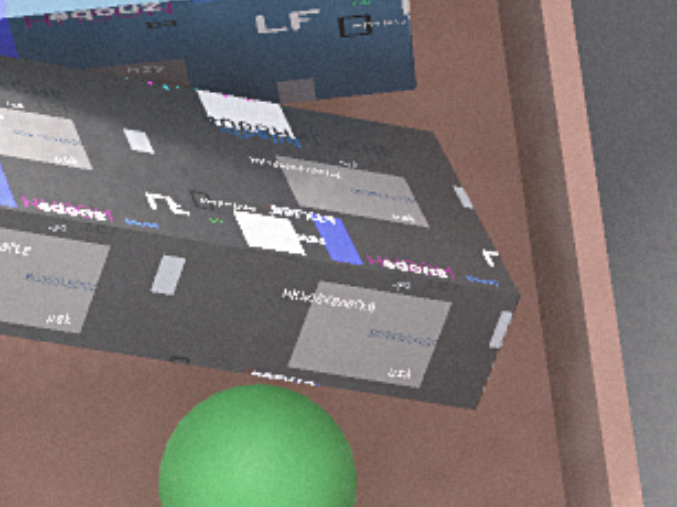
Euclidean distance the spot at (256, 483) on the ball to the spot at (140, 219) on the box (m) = 0.11
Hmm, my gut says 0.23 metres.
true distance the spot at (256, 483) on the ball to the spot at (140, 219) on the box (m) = 0.11
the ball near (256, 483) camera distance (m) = 1.48
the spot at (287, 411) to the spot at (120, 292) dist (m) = 0.1
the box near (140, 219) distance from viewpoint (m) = 1.4
